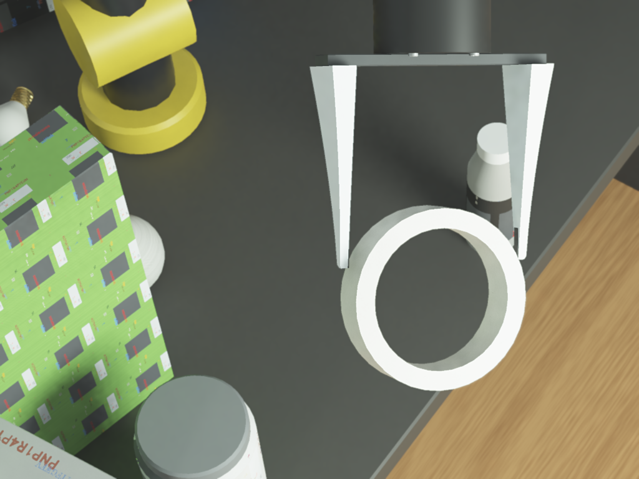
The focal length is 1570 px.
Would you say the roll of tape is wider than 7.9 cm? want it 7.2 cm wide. Yes
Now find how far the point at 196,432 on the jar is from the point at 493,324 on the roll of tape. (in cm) 27.2 cm
